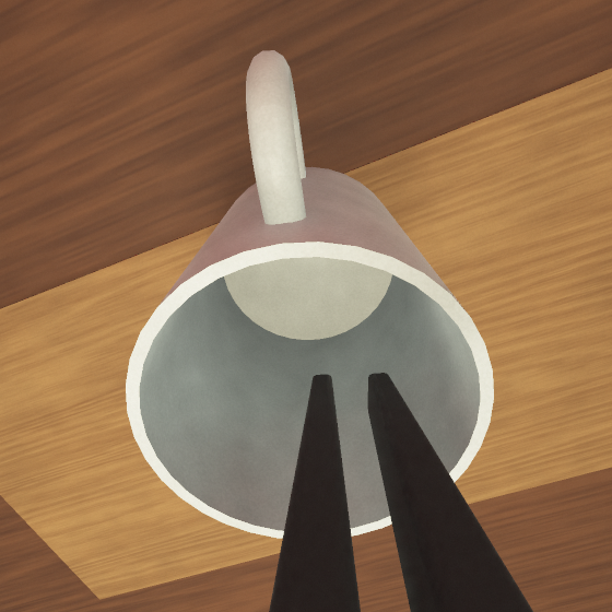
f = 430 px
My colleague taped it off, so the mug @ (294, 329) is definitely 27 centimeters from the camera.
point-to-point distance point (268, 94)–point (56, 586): 47 centimeters
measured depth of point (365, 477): 17 centimeters
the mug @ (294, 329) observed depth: 27 centimeters
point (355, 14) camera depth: 21 centimeters
